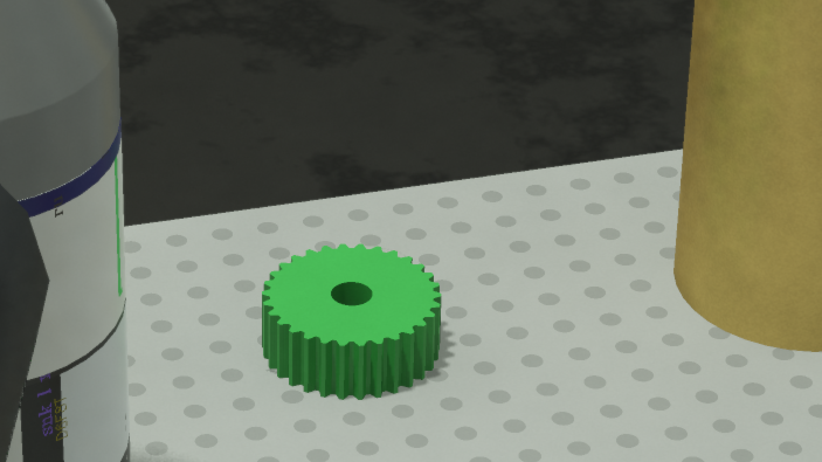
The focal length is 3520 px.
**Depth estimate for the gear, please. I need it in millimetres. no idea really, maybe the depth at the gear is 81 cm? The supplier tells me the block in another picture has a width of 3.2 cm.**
Approximately 846 mm.

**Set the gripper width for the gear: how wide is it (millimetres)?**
It measures about 43 mm.

